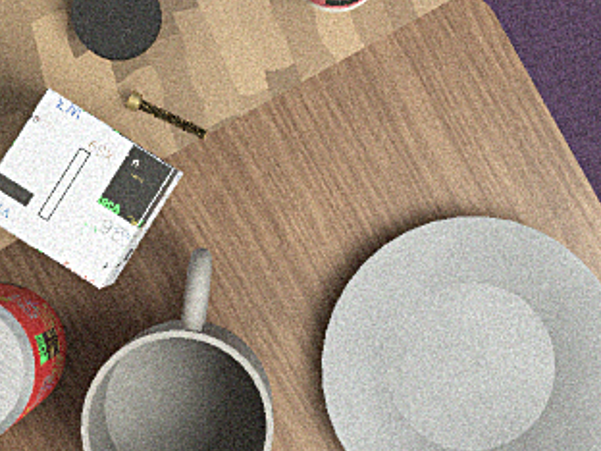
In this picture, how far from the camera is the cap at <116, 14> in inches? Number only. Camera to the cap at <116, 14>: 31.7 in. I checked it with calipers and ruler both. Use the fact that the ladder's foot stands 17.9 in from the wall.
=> 31.7
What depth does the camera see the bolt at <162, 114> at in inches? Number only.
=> 32.1
